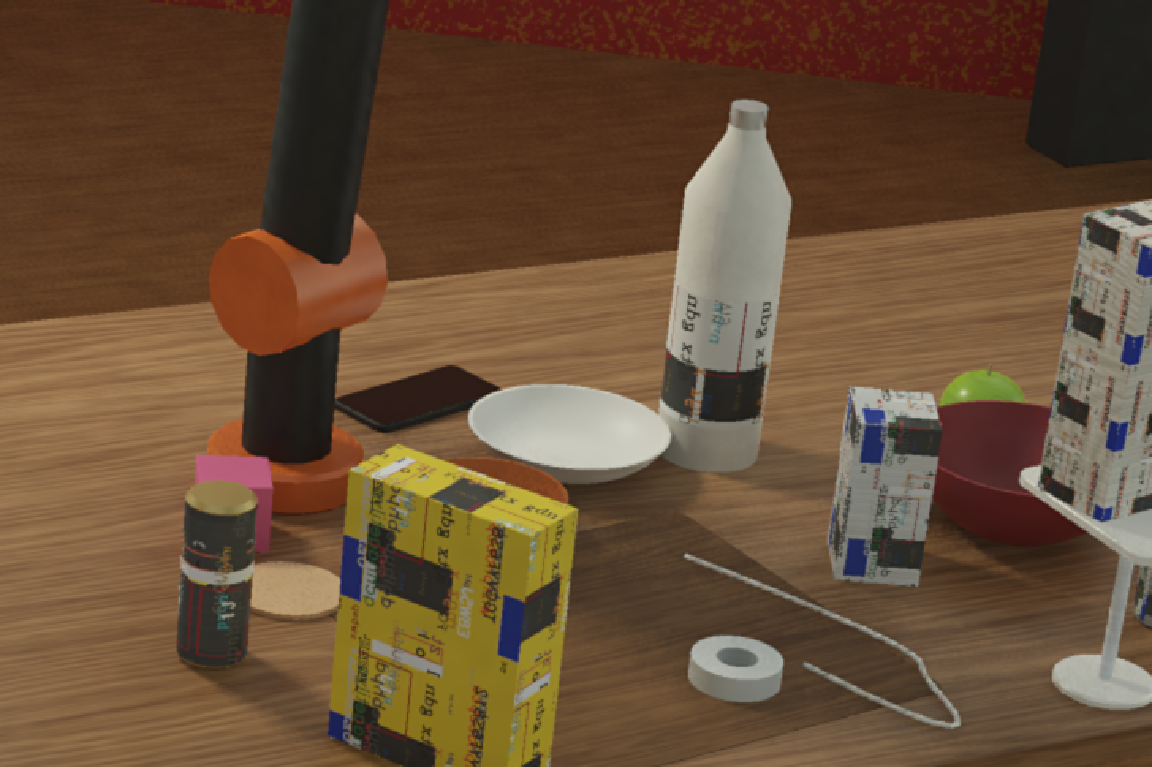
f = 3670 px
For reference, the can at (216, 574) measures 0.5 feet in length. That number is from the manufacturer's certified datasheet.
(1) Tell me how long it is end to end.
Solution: 0.5 feet
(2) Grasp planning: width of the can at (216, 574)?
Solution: 0.2 feet
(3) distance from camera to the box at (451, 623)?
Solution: 9 feet
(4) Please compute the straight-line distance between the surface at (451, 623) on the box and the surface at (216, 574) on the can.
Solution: 0.8 feet
